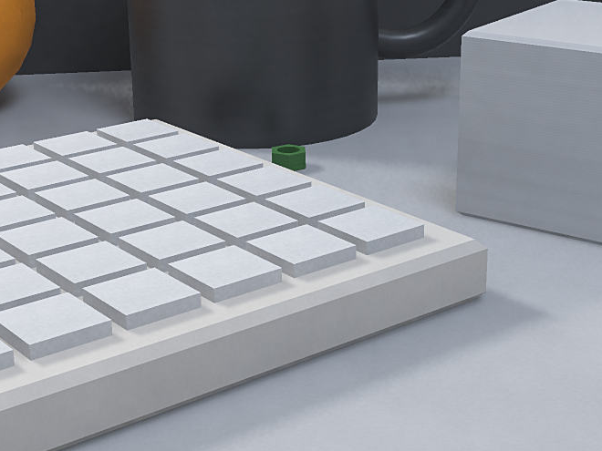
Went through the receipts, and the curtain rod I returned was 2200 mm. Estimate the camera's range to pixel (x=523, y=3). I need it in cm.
48.7 centimeters
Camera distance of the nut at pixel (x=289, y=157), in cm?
35.1 centimeters
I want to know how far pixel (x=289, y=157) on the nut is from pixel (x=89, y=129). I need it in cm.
8 centimeters
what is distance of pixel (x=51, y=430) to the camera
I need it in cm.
20.6 centimeters
